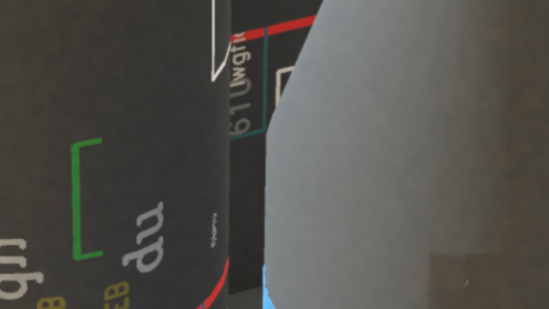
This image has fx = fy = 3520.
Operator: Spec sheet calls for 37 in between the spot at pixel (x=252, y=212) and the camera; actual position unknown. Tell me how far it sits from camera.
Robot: Maybe 28.8 in.
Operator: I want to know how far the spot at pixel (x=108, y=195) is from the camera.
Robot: It's roughly 22.7 in from the lens.
